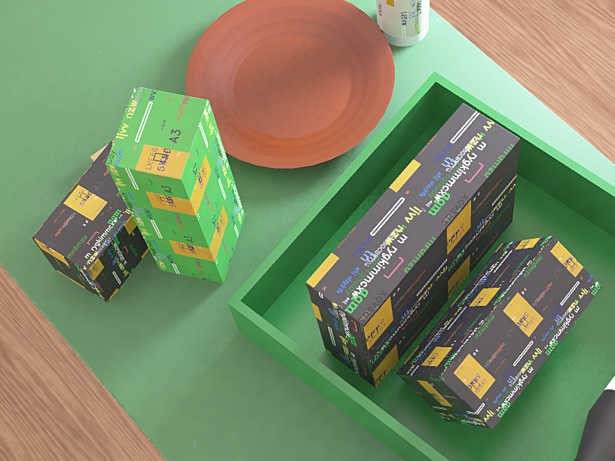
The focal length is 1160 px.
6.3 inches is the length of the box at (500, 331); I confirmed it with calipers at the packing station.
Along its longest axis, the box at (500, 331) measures 6.3 inches.
